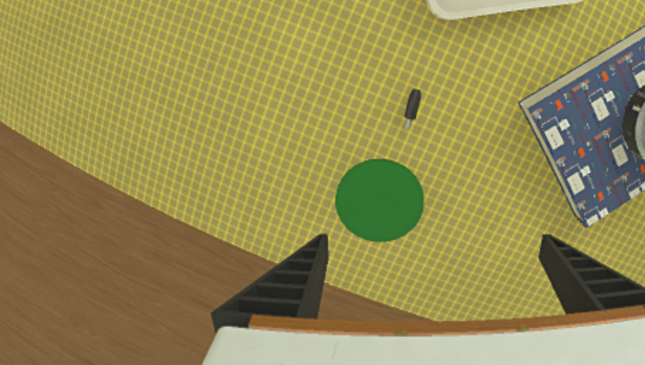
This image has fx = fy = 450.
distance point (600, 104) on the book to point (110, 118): 52.7cm
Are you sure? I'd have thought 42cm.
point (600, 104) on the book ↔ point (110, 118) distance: 52.7cm
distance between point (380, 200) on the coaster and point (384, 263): 7.7cm
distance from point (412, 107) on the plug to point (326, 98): 8.6cm
